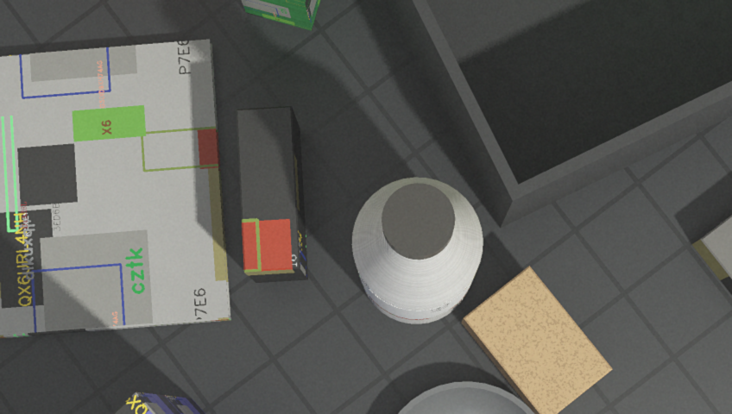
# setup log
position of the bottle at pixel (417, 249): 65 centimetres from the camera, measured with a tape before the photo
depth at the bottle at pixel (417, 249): 65 centimetres.
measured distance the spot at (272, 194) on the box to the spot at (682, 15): 21.9 centimetres.
